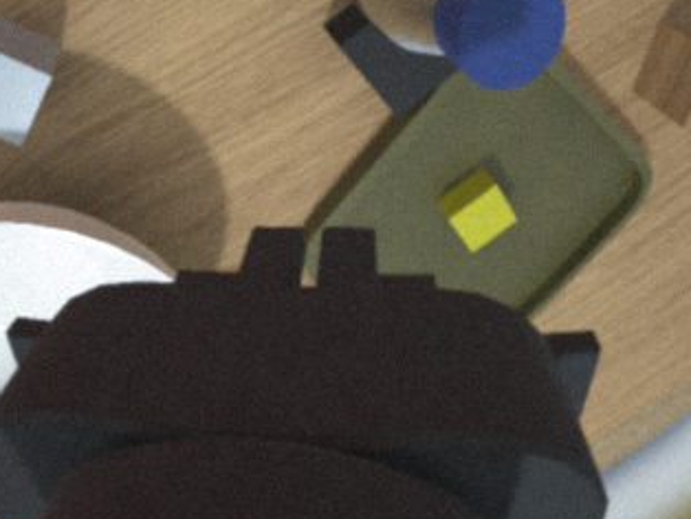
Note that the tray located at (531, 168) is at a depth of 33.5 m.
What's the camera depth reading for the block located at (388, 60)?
23.5 centimetres
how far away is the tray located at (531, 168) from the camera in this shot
Roughly 33.5 centimetres. The 33.5 m figure must have the wrong number or unit.
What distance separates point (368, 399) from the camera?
6.3 centimetres
